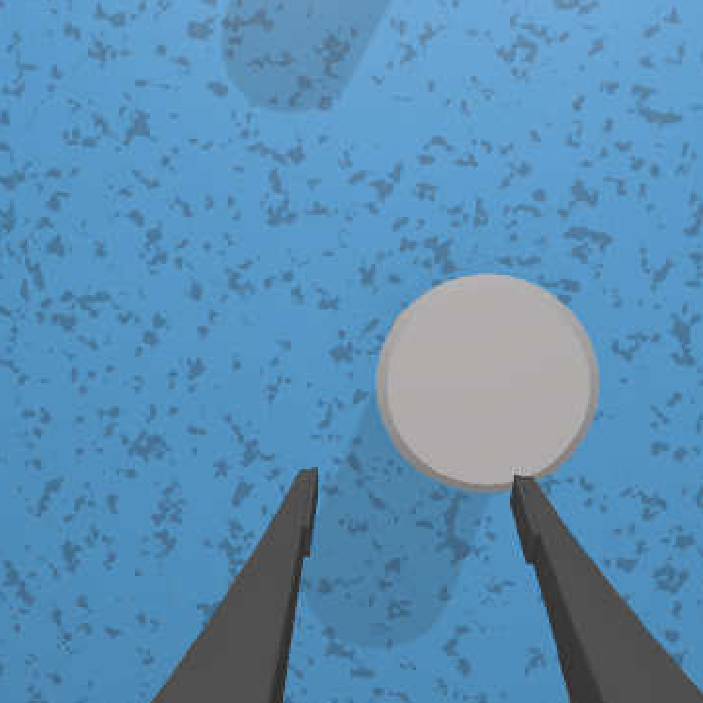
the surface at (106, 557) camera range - 34.1 cm
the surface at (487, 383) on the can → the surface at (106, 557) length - 25.2 cm
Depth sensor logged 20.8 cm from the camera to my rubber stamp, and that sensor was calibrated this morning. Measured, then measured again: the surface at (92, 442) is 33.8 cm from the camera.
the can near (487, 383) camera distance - 19.9 cm
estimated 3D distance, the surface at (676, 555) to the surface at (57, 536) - 33.1 cm
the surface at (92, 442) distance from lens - 33.8 cm
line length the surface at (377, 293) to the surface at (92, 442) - 17.6 cm
